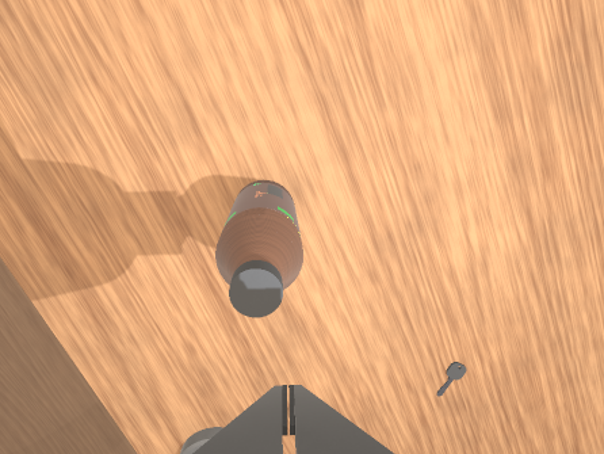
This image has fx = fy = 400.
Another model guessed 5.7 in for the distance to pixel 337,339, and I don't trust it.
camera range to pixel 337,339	17.7 in
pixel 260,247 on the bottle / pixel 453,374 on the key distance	13.5 in
